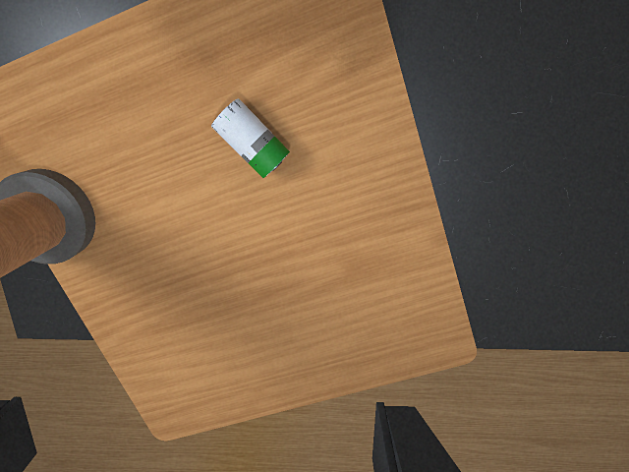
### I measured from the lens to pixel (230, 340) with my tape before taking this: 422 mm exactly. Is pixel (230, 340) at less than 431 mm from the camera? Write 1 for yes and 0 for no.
1

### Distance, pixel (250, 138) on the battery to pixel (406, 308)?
approx. 217 mm

